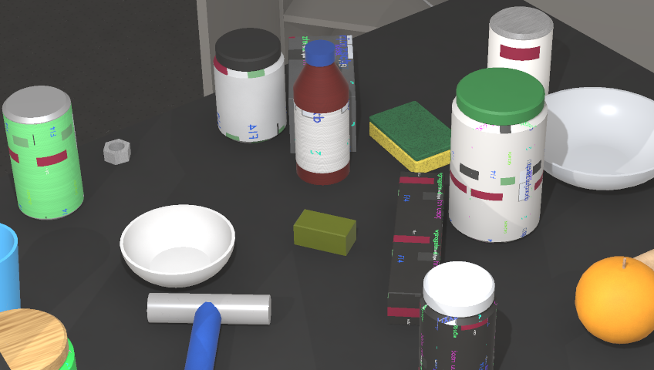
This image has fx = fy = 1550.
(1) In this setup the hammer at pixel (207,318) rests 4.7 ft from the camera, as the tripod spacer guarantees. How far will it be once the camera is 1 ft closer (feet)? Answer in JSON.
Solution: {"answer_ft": 3.7}
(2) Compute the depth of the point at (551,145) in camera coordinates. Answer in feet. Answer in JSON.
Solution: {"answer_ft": 5.5}
